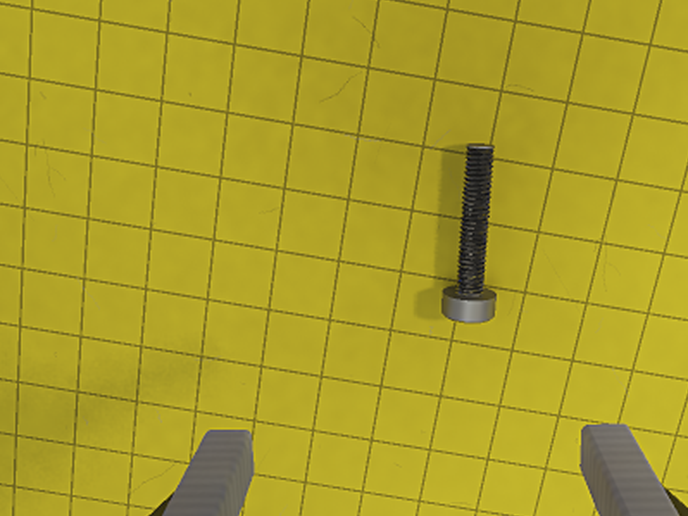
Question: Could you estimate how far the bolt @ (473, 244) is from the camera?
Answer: The camera is 0.22 m from the bolt @ (473, 244).

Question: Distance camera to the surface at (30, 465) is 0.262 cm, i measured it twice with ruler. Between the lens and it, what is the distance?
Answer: Roughly 0.262 m. The 0.262 cm figure must have the wrong number or unit.

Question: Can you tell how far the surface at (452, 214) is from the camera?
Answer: The camera is 0.23 m from the surface at (452, 214).

